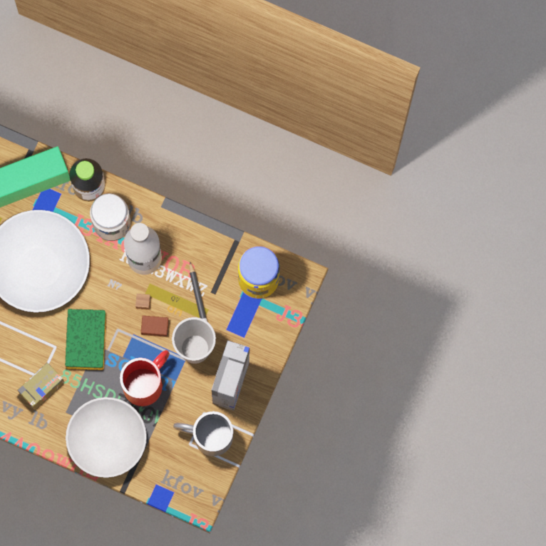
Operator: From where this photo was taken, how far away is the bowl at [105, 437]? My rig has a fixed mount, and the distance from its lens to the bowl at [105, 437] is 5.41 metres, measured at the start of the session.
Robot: 5.41 metres
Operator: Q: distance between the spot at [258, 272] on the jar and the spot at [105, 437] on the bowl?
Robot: Approximately 0.46 metres
